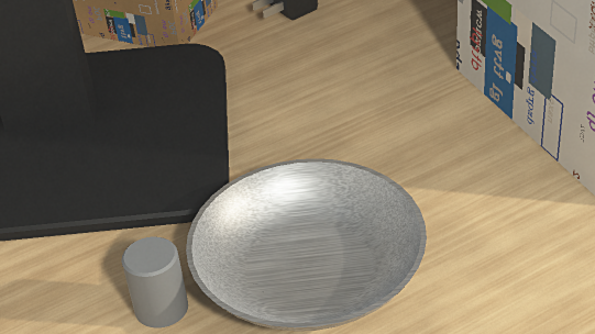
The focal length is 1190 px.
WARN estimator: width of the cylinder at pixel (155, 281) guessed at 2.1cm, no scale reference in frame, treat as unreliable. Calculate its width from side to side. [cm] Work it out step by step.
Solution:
Distance from the camera ≈ 61.2 cm
Opposite edges: (129, 288), (181, 275)
Span in the image = √((181 − 129)² + (288 − 275)²) = 54 px
True span = distance from the camera × span in the image ÷ focal length = 61.2 × 54 ÷ 1190 = 2.8 cm
